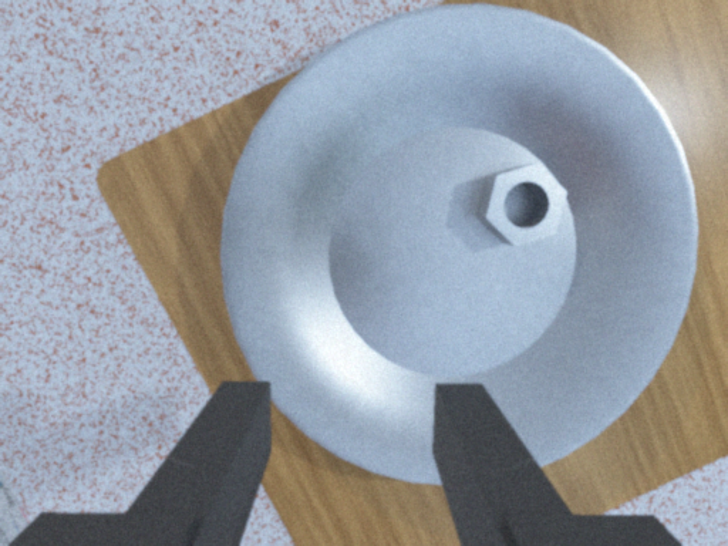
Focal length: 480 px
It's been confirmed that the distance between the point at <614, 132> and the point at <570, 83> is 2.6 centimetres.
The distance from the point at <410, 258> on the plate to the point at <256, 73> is 9.5 centimetres.
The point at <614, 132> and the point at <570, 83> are 2.6 centimetres apart.
